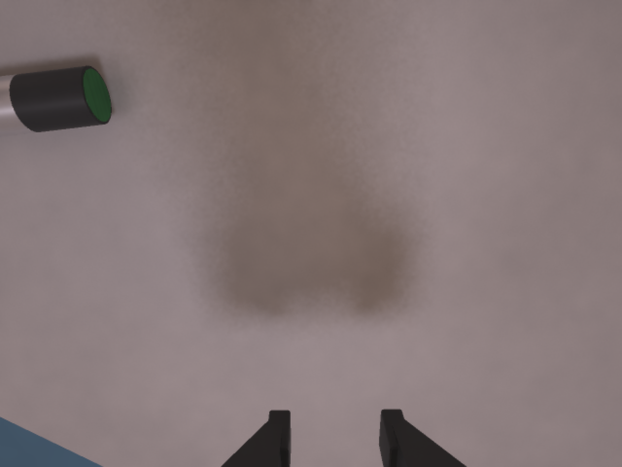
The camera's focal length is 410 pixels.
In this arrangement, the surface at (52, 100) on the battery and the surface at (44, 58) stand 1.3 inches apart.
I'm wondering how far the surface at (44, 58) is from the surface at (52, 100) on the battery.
1.3 inches

